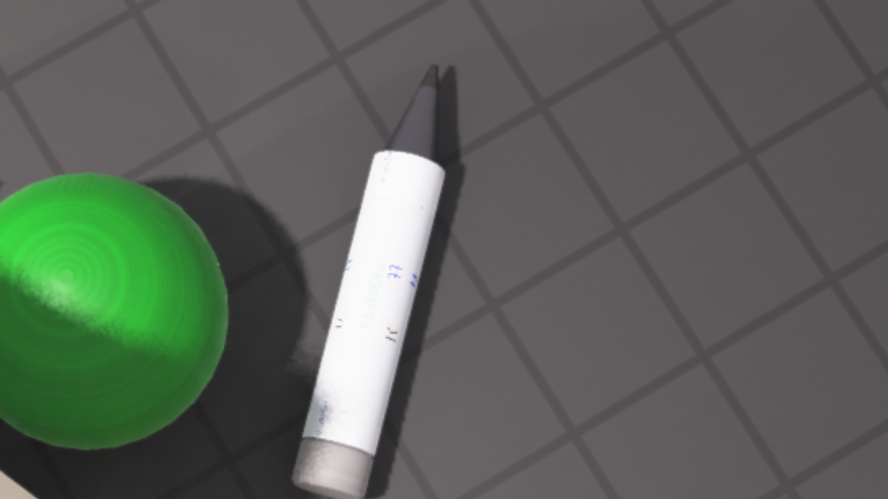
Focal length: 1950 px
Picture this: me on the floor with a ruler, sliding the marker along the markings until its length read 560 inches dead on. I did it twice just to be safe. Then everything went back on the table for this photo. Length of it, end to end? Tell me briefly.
It looks closer to 4.6 inches, so I'd double-check that 560 inches.
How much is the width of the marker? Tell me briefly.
I'd say 0.7 inches.
